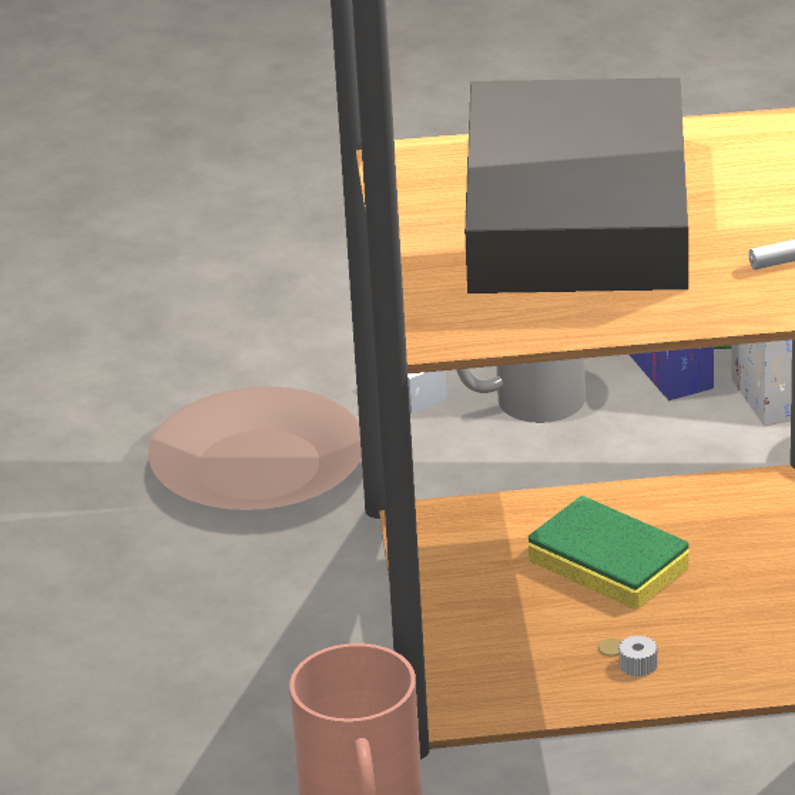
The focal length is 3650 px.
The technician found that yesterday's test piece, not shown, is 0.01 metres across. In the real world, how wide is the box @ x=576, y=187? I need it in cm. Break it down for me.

Depth ~ 242.1 cm
Edges: (467, 187), (686, 183)
Apparent size = sqrt((686 - 467)**2 + (187 - 183)**2) = 219 px
Real size = depth * apparent size / focal length = 242.1 * 219 / 3650 = 14.5 cm
